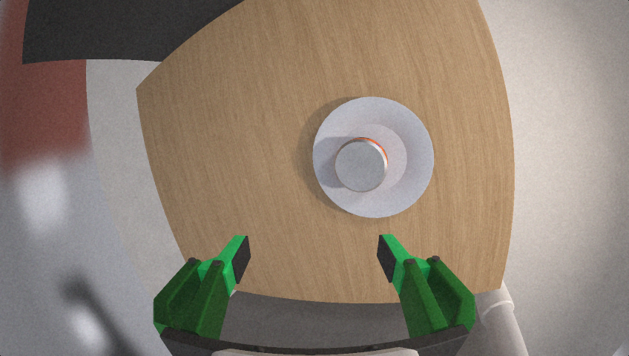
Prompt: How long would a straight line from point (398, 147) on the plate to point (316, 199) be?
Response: 17.9 cm

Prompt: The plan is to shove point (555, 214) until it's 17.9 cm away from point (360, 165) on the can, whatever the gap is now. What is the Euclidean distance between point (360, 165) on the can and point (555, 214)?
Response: 149 cm

